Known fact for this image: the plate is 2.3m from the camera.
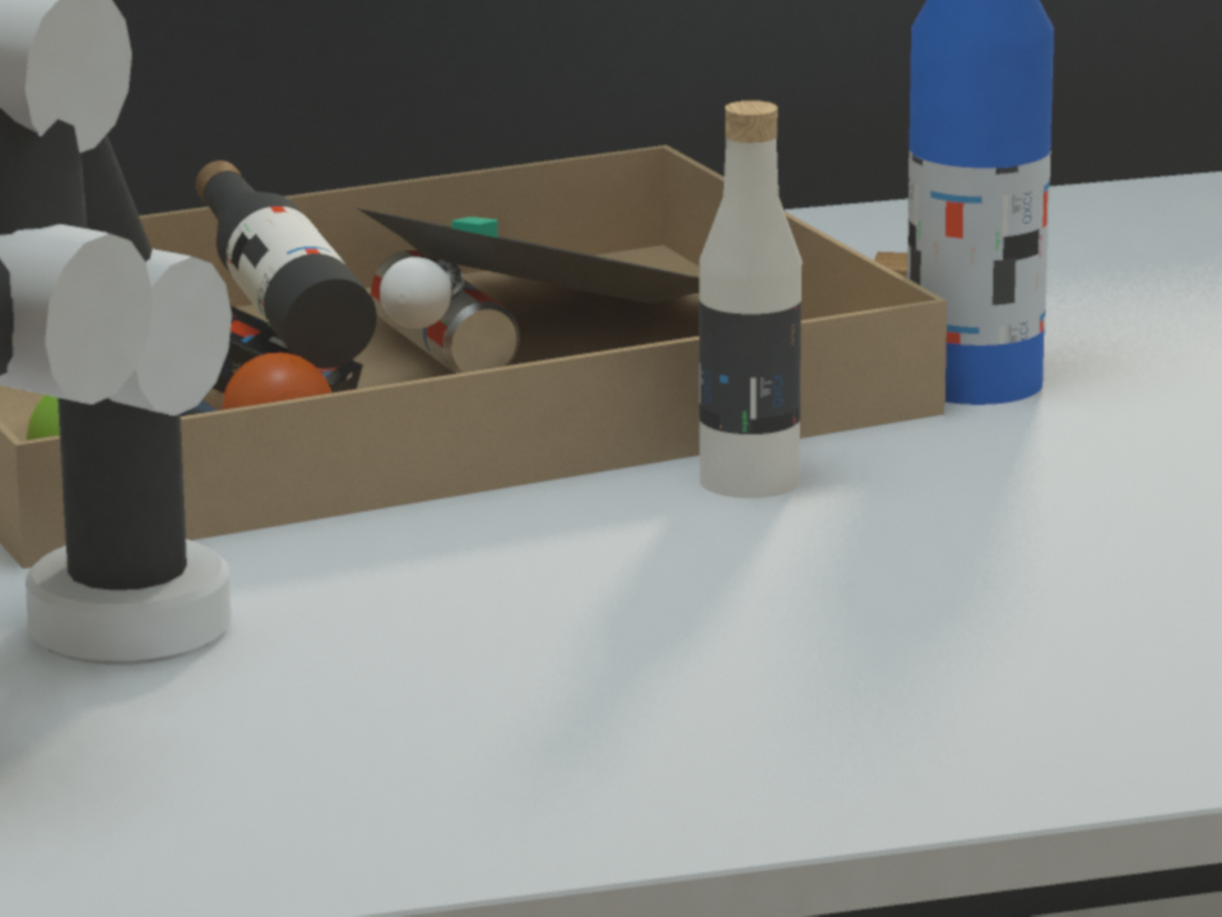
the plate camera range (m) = 2.3
